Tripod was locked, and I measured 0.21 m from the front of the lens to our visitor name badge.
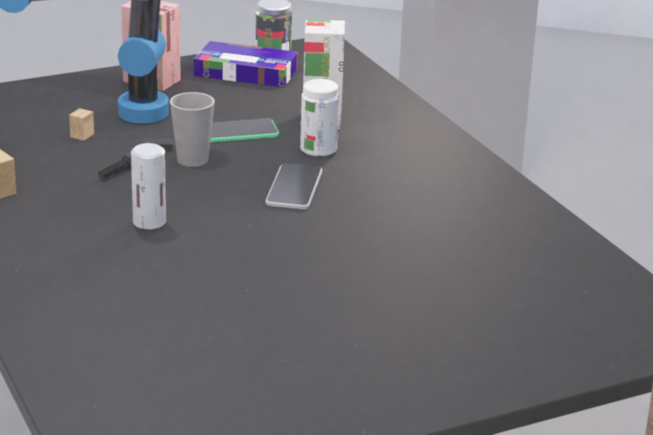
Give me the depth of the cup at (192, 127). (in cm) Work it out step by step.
Real span ~ 6.3 cm
Opposite edges: (174, 129), (210, 129)
Span in the image = 210 - 174 = 36 px
Focal length ~ 1520 px
Distance from the camera = focal length * real span / span in the image = 1520 * 6.3 / 36 = 266.0 cm
